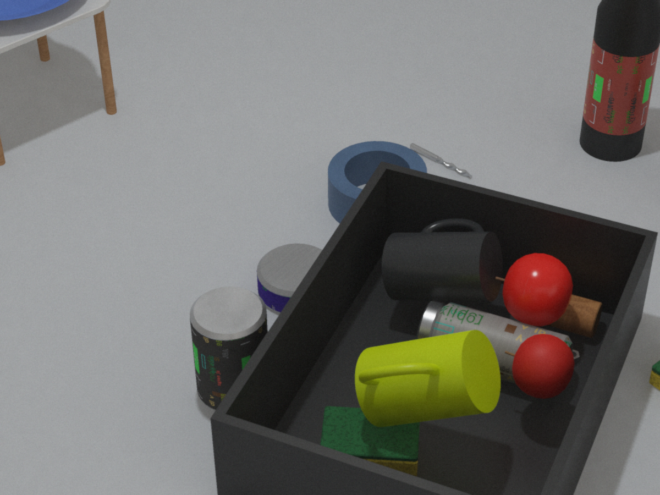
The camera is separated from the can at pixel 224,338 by 133 cm.
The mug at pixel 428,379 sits 126 cm from the camera.
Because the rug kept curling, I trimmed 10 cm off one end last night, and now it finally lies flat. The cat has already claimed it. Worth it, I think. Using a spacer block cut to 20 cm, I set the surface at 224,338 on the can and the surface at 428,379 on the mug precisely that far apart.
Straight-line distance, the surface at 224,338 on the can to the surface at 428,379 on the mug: 20 cm.
